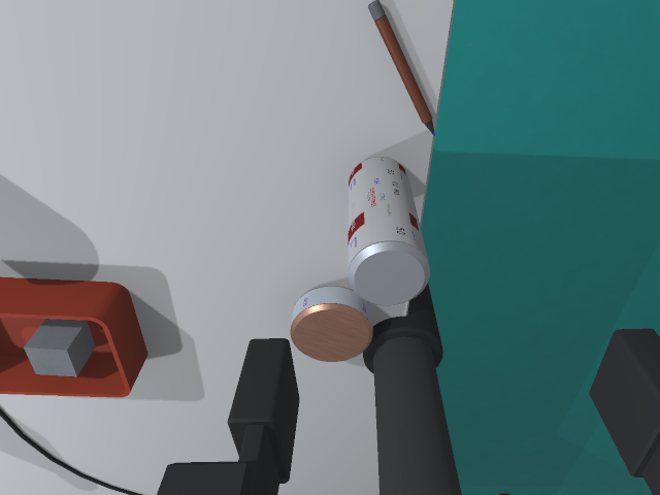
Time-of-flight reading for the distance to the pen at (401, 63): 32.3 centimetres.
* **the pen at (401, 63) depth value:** 32.3 centimetres.
